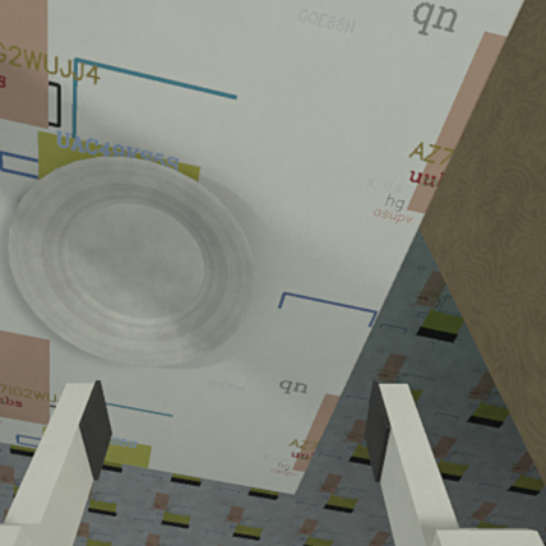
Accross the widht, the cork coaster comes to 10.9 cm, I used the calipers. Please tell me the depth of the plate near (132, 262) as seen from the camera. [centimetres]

36.7 cm

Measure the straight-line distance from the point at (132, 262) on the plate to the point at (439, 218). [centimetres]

87.6 cm

